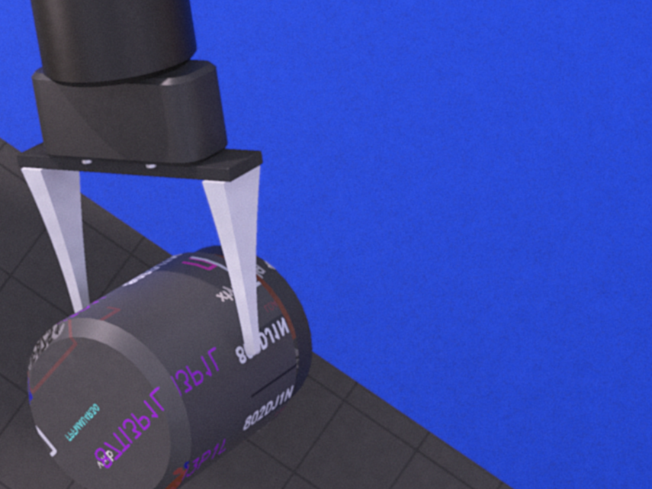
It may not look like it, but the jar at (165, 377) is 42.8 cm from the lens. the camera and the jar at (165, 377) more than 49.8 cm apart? No
